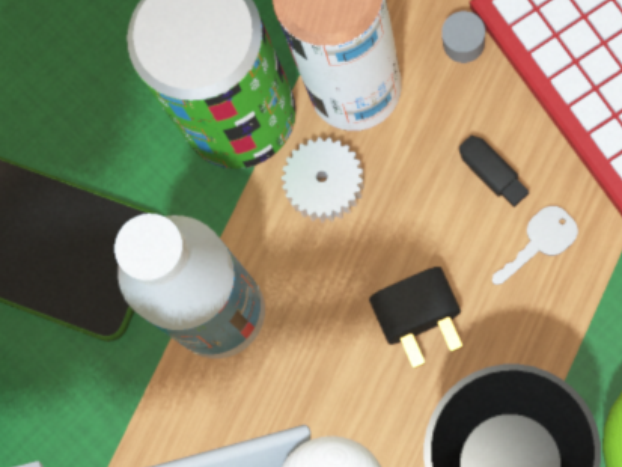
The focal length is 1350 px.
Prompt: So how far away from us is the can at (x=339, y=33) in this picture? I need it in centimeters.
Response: Around 64 centimetres

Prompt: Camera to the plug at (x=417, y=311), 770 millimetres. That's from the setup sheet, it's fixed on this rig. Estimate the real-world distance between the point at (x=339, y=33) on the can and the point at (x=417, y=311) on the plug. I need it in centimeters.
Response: Around 17.2 centimetres

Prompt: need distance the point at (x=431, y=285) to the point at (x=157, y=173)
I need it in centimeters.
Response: Around 18.9 centimetres

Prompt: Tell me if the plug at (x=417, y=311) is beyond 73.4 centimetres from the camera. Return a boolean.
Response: True

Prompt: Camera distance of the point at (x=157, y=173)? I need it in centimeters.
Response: Around 84 centimetres

